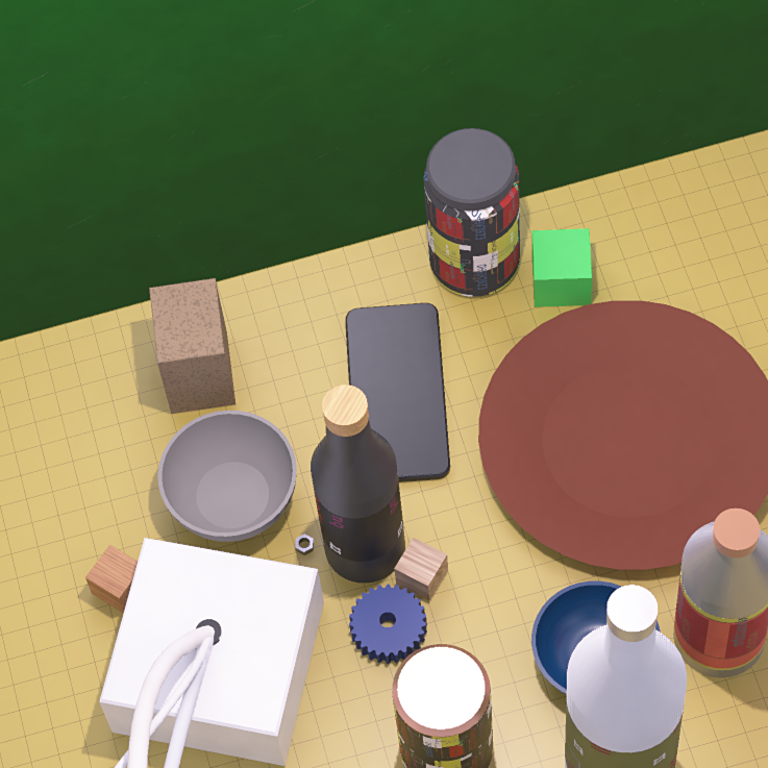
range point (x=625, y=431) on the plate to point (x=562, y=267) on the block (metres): 0.13
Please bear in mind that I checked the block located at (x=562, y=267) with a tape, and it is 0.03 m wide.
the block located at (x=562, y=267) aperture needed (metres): 0.03
